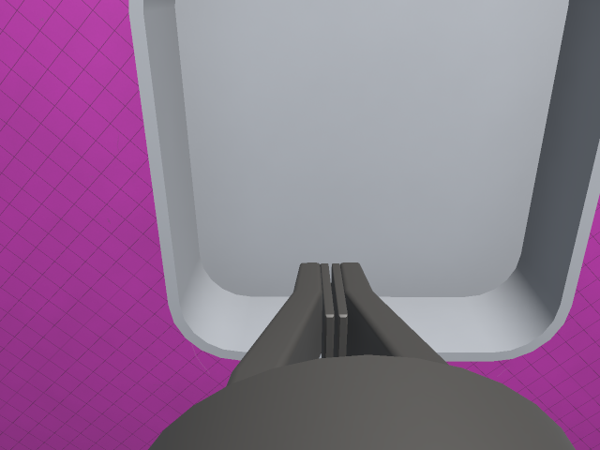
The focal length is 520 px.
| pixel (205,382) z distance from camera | 37.8 cm |
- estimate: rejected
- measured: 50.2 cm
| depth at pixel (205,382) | 50.2 cm |
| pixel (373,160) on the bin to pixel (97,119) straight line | 21.2 cm |
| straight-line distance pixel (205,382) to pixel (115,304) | 11.5 cm |
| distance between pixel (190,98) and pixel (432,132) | 18.2 cm |
